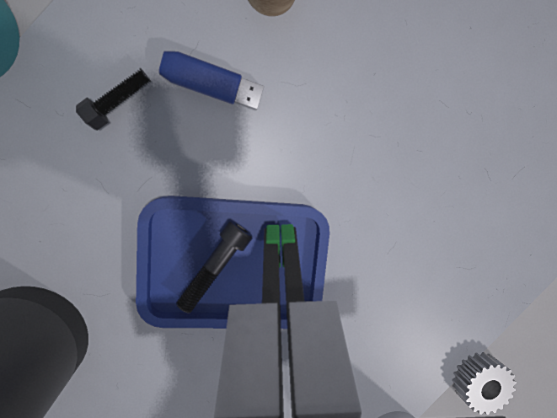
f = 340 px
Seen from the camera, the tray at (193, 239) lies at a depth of 7.3 inches.
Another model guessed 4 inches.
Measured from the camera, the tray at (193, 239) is 7.3 inches away.
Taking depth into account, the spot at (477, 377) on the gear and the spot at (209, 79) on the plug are 9.3 inches apart.
